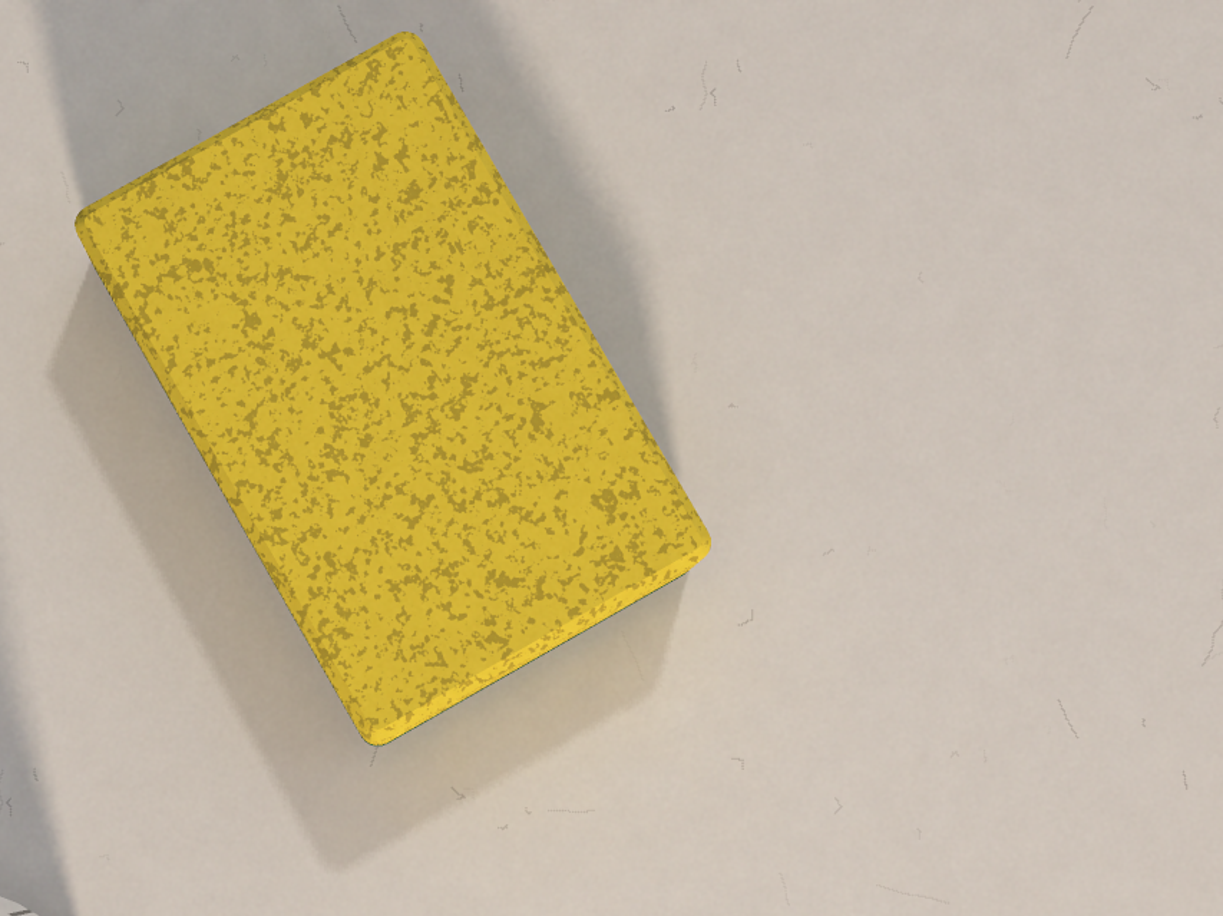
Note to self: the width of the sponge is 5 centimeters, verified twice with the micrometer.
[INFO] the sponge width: 5 centimeters
